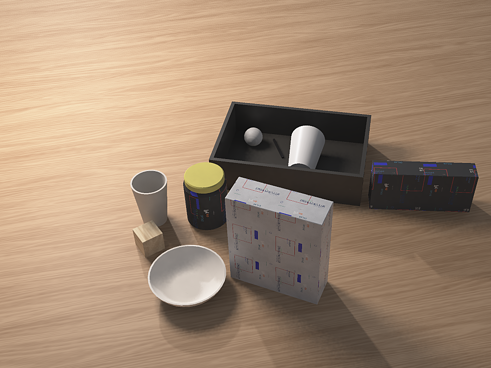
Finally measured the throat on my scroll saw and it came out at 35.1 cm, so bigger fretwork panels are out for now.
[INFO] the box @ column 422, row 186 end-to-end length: 19.4 cm
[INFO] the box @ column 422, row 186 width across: 9.8 cm
